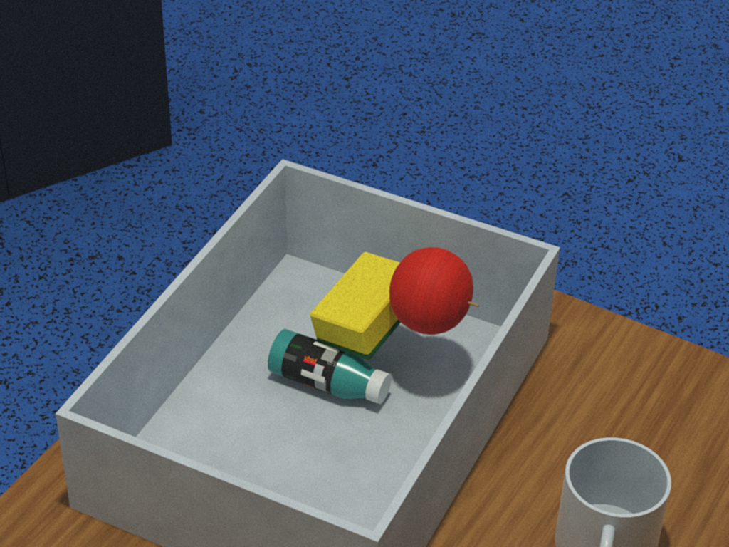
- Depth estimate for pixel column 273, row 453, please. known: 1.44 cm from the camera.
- It looks closer to 1.44 m, so I'd double-check that 1.44 cm.
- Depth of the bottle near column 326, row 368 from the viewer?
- 1.47 m
